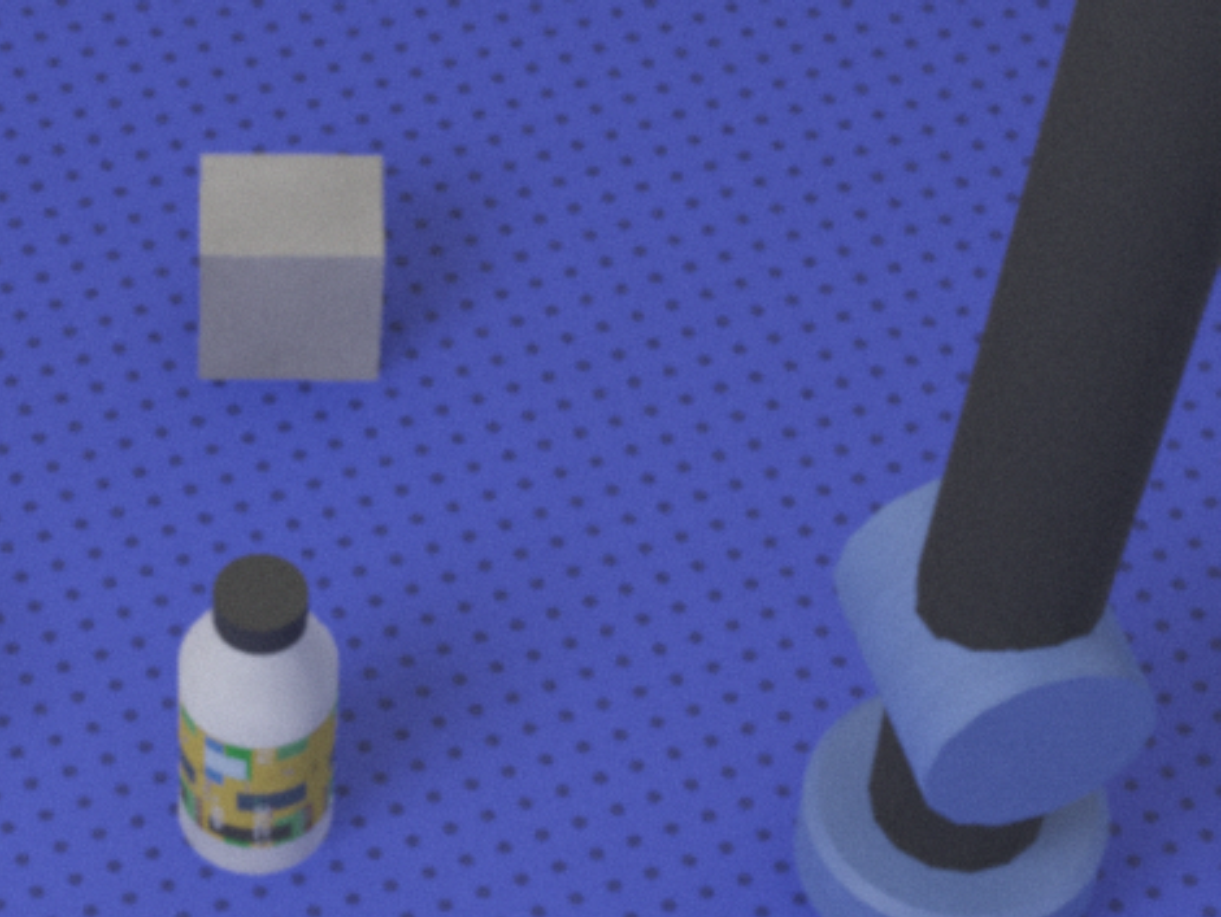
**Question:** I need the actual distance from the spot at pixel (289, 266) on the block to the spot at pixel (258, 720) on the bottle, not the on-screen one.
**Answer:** 21 cm

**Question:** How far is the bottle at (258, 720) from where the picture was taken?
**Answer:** 154 cm

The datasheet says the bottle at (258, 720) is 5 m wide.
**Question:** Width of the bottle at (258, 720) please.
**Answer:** About 5 cm, going by the photo. Is 5 m a typo?

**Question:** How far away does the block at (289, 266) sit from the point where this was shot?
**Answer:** 167 cm

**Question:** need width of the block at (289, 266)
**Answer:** 6 cm

